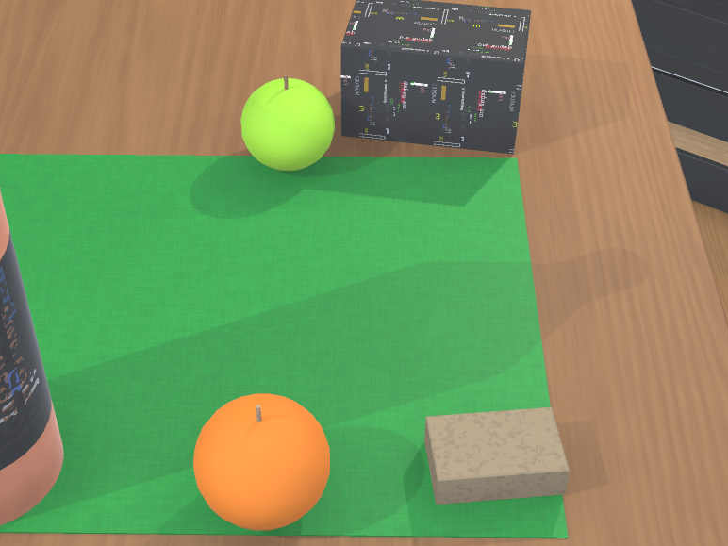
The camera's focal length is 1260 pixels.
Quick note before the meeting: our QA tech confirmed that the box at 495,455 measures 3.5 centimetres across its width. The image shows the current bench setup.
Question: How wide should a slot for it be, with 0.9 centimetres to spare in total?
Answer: 4.4 centimetres

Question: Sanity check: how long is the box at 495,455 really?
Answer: 5.2 centimetres

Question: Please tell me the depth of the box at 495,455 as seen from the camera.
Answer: 48.1 centimetres

